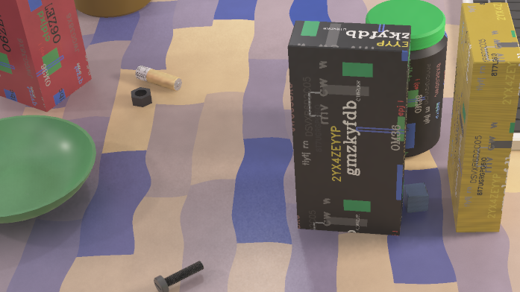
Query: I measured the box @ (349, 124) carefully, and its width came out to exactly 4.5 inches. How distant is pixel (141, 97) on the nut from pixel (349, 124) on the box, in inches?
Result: Straight line: 15.5 inches.
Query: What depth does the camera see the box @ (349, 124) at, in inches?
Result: Depth: 36.1 inches.
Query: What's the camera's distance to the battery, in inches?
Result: It's 48.3 inches away.
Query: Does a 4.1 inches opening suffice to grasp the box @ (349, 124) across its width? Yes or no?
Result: no
